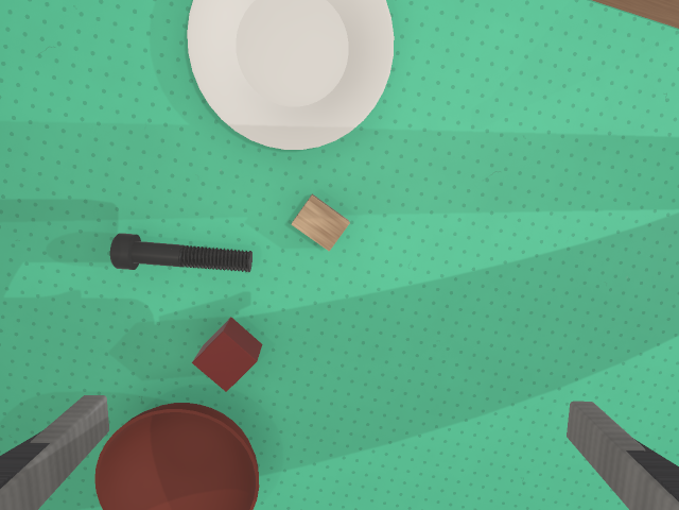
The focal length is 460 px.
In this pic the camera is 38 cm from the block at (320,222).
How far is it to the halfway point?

19 cm.

